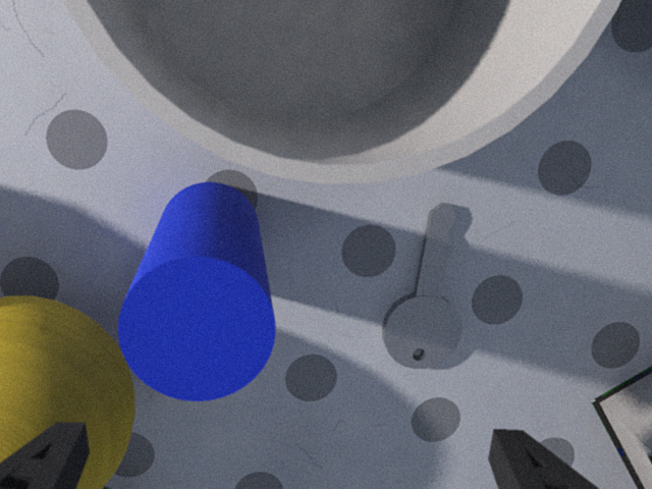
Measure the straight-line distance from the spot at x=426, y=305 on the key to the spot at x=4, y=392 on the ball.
113 mm.
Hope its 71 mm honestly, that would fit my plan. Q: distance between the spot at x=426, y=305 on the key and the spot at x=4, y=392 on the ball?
113 mm.
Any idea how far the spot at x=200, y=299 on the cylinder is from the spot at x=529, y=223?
115 mm.
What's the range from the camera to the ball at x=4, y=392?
132 mm.
